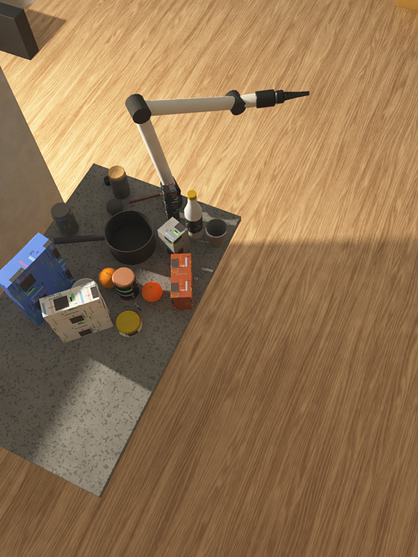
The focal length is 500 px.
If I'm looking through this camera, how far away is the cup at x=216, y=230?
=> about 1.79 m
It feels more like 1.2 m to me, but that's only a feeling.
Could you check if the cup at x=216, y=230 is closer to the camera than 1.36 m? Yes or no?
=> no
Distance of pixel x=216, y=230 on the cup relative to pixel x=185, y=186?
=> about 1.28 m
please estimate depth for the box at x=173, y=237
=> about 1.67 m
